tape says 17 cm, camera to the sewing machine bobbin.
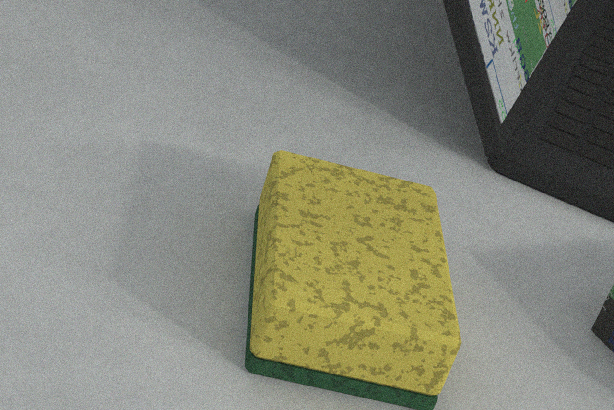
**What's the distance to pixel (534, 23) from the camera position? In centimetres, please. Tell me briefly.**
Looks like 64.5 centimetres.

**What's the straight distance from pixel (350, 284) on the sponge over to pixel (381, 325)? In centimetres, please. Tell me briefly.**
It's about 2 centimetres.

